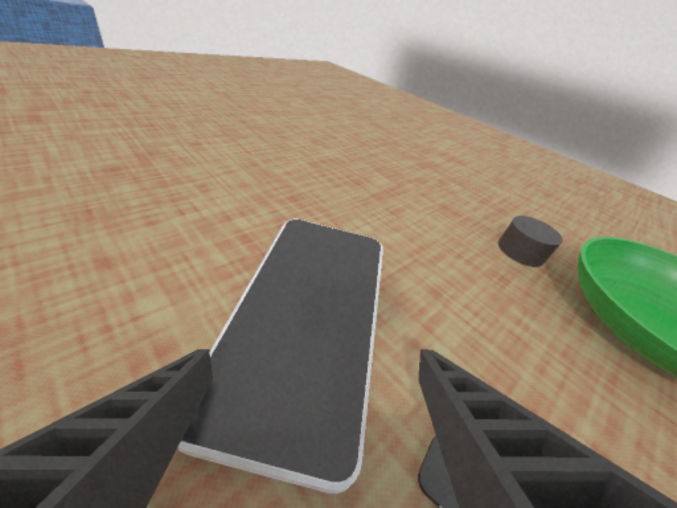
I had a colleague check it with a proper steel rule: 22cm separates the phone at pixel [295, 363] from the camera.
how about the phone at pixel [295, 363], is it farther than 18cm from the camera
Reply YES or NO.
YES
